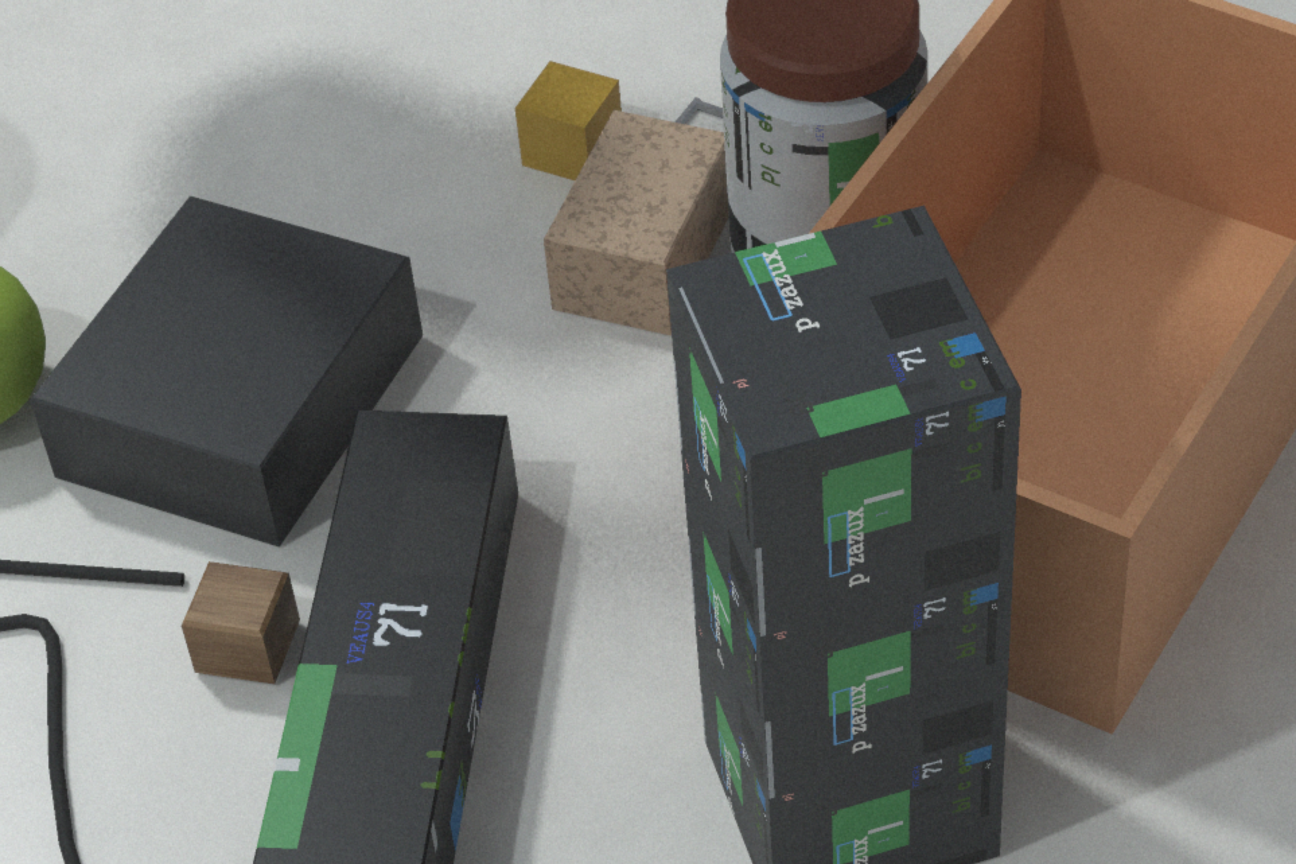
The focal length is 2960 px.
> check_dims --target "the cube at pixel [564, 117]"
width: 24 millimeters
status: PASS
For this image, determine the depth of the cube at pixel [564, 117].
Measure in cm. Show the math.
Physical size ~ 2.4 cm (given)
Opposite edges: (526, 93), (596, 140)
Size in pixels = sqrt((596 - 526)**2 + (140 - 93)**2) = 84 px
Depth = focal length * physical size / size in pixels = 2960 * 2.4 / 84 = 84.6 cm
